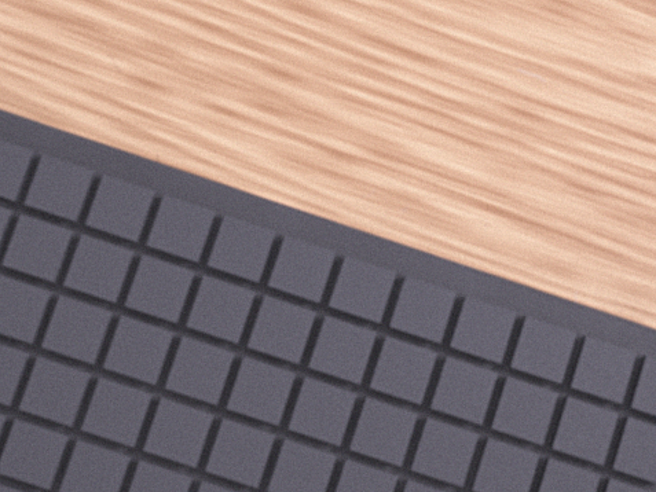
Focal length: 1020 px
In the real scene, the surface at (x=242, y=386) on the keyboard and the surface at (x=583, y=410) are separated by 0.101 m, point to point.
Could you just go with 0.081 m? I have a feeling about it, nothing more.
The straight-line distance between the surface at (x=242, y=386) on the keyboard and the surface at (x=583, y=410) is 0.101 m.
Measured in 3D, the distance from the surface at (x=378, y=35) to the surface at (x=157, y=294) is 0.11 m.
